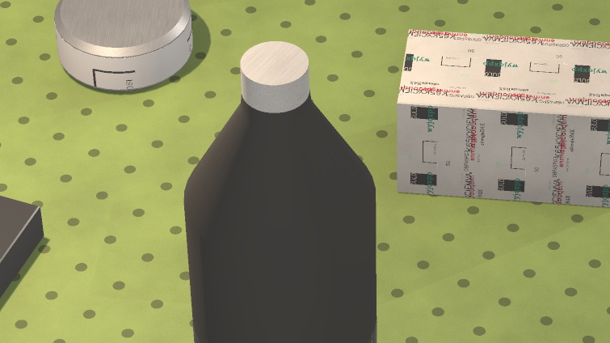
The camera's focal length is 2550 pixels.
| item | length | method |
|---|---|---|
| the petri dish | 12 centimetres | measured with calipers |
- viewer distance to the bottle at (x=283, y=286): 114.3 centimetres.
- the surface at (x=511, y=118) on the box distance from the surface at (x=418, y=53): 7.3 centimetres.
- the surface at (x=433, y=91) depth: 146.5 centimetres.
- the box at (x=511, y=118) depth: 145.5 centimetres.
